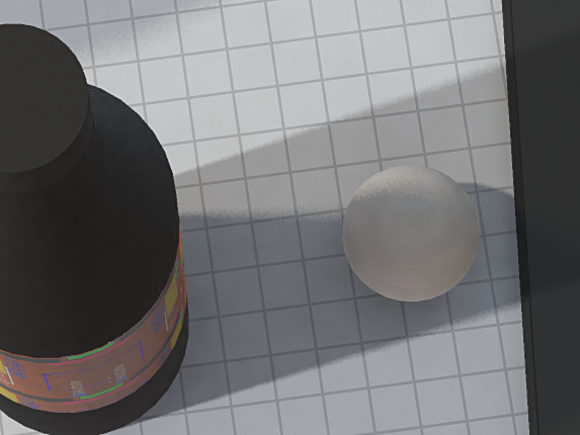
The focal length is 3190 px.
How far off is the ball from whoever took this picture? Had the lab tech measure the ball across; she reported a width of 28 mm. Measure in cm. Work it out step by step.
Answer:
Actual size ≈ 2.8 cm (given)
Edge pixels: (342, 233), (479, 233)
Size in the image = 479 - 342 = 137 px
Depth = focal length × actual size / size in the image = 3190 × 2.8 / 137 = 65.2 cm
